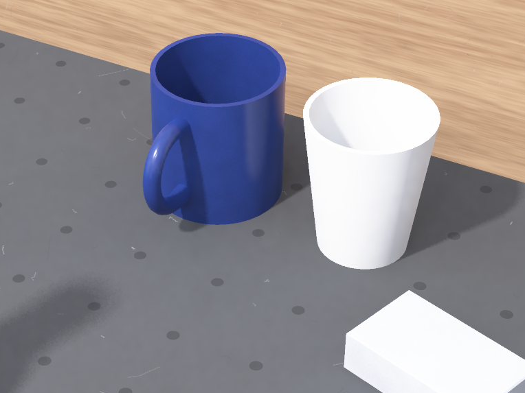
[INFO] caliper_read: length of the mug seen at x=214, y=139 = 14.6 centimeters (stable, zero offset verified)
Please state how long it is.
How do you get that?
Real span = 14.6 cm (given)
There's nothing to calculate: the length is 14.6 cm.
